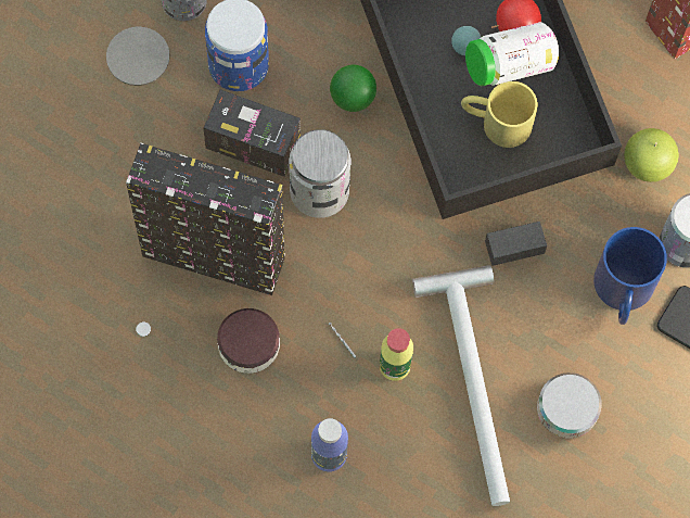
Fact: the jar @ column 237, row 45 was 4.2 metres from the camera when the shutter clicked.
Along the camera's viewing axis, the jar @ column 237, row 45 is 4.2 metres out.
